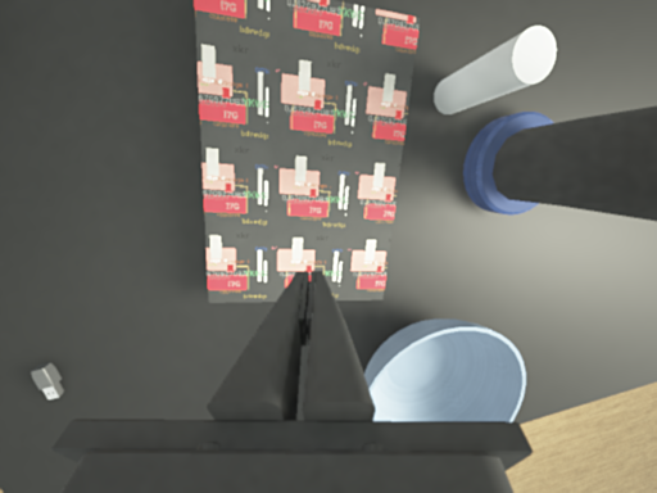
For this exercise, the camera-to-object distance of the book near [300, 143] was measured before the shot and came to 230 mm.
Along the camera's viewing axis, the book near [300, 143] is 230 mm out.
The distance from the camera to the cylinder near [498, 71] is 193 mm.
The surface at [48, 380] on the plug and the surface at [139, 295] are 122 mm apart.
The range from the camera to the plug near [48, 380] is 263 mm.
